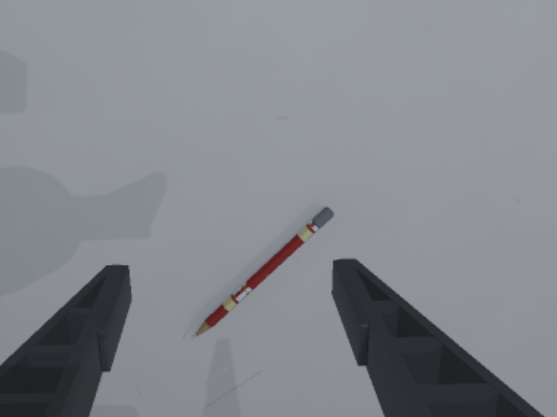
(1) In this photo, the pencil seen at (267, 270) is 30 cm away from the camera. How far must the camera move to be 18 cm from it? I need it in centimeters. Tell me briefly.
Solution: Going by the figure you gave, it's 12 cm.
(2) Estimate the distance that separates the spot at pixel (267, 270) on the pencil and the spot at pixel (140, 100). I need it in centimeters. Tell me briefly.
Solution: It comes to 10.8 cm.
